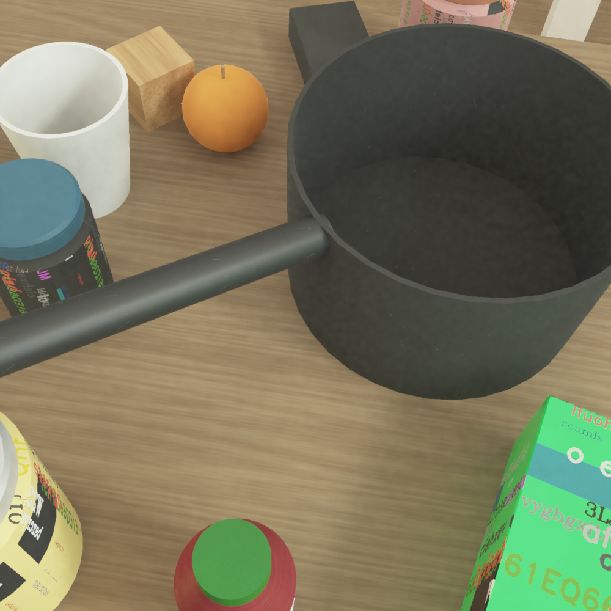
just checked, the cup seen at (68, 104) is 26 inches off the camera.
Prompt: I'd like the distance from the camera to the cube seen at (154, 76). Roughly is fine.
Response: 27 inches

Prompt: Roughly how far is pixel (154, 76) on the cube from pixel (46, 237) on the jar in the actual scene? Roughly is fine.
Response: 10 inches

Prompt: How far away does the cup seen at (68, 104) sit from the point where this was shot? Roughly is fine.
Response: 26 inches

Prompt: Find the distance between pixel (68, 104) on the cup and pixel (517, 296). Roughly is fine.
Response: 16 inches

